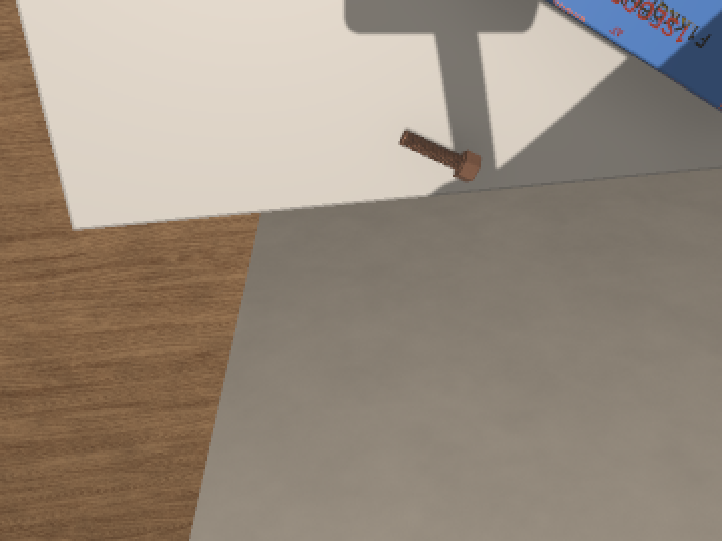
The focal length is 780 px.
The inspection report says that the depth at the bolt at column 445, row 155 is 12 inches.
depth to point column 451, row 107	12 inches.
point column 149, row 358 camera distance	52.2 inches.
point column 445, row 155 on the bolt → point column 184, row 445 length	47.4 inches.
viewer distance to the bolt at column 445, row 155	12 inches.
